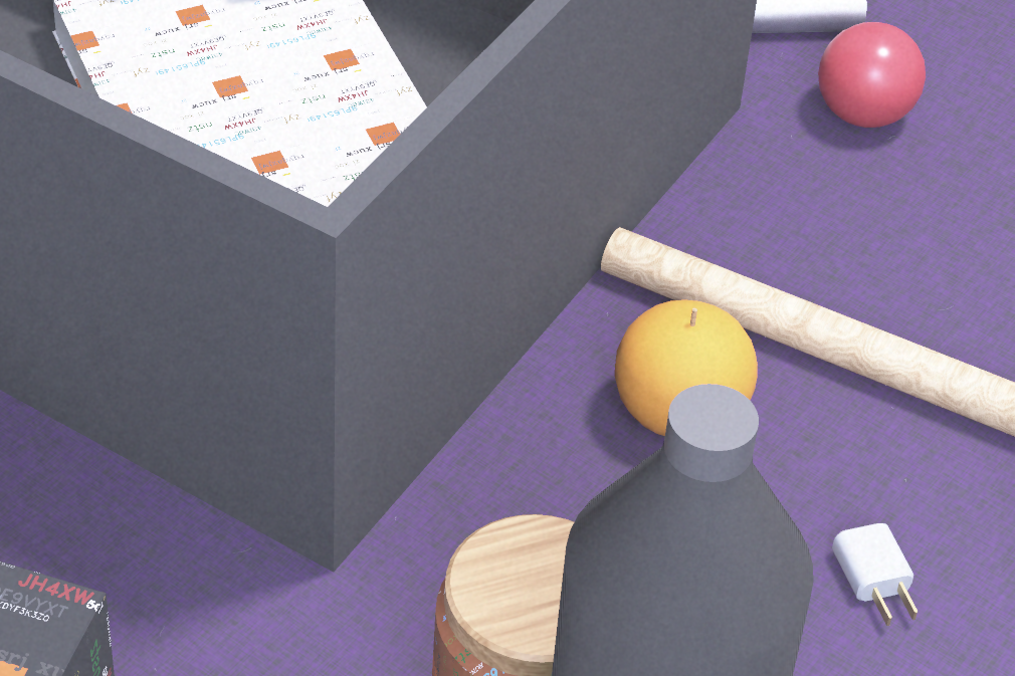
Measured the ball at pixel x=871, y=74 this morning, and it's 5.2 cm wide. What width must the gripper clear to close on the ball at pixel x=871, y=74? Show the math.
True size = 5.2 cm (from the question)
So the width is 5.2 cm.
